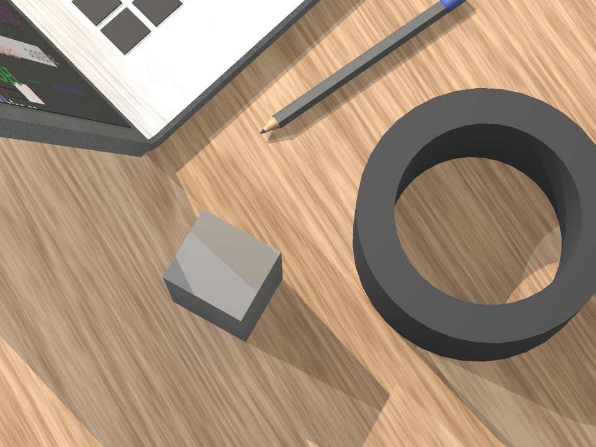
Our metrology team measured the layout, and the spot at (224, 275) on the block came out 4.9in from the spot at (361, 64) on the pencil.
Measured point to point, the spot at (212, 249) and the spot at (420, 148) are 3.6in apart.
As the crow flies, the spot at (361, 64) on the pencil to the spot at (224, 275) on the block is 4.9in.
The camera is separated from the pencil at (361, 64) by 25in.
